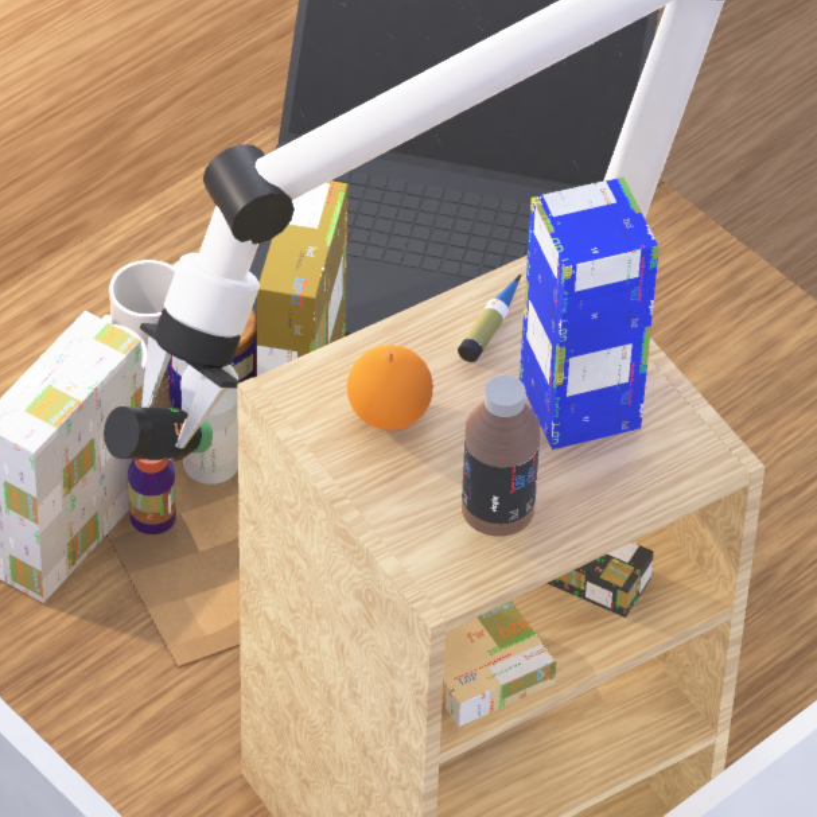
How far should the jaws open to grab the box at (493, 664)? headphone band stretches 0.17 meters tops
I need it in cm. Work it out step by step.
Distance ≈ 321.1 cm
Edges: (444, 683), (537, 639)
Apparent size = sqrt((537 - 444)^2 + (683 - 639)^2) = 103 px
Focal length ≈ 4120 px
Physical size = distance * apparent size / focal length = 321.1 * 103 / 4120 = 8.0 cm
